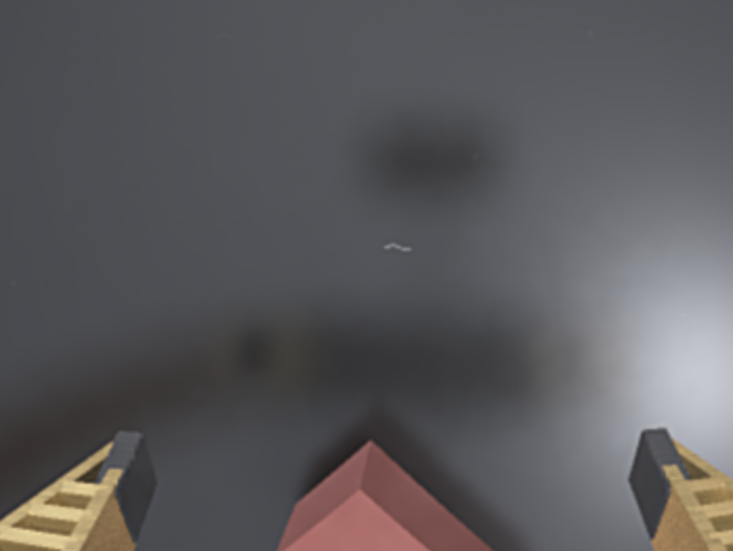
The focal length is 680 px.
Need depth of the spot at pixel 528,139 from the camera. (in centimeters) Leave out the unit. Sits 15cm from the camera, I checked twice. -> 15
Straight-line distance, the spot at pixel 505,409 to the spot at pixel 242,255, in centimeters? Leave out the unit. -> 7.3
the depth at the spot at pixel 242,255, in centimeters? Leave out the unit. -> 16.1
